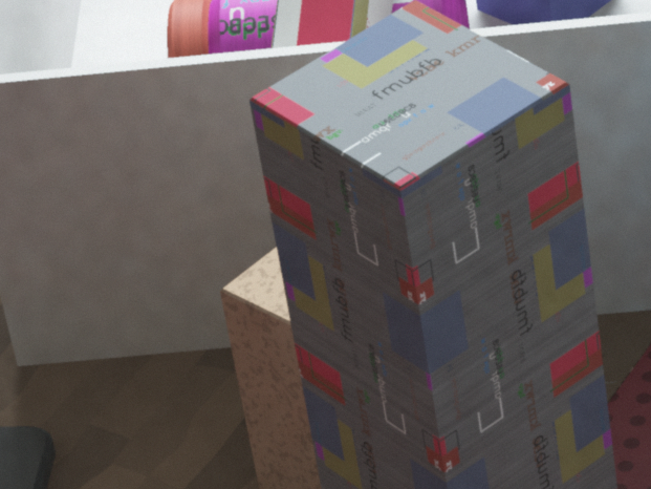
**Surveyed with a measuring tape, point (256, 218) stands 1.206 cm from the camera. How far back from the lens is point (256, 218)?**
It looks closer to 1.206 m, so I'd double-check that 1.206 cm.

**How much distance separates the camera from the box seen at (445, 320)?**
1.013 m

